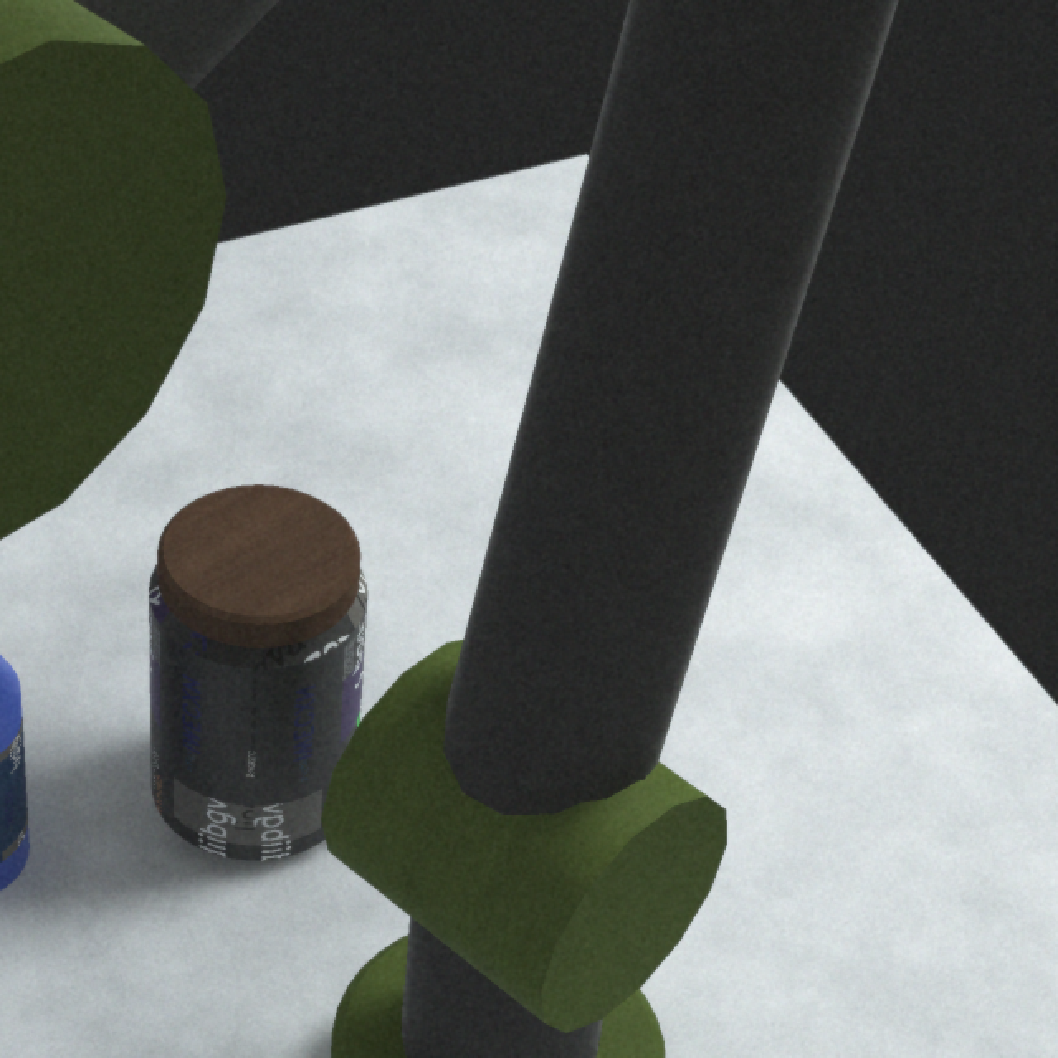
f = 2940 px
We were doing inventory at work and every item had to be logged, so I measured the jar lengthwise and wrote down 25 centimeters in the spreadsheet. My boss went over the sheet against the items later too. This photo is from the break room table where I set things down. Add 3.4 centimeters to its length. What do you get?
28.4 centimeters
